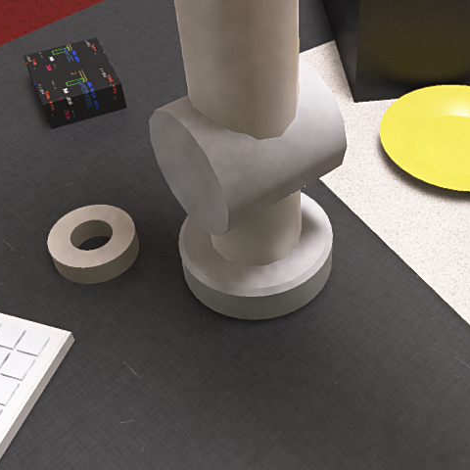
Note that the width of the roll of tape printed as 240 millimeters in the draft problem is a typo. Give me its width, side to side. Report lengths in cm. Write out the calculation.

Distance ≈ 52.7 cm
Edge pixels: (51, 255), (135, 232)
Apparent size = sqrt((135 - 51)^2 + (255 - 232)^2) = 87 px
Focal length ≈ 700 px
True size = distance * apparent size / focal length = 52.7 * 87 / 700 = 6.5 cm
